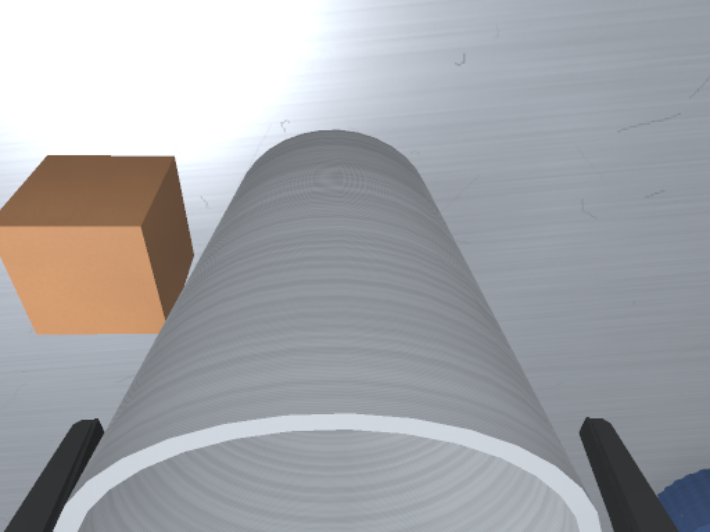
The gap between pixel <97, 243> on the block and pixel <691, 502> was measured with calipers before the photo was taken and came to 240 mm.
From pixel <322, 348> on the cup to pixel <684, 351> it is 165 mm.
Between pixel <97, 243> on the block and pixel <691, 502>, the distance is 240 mm.
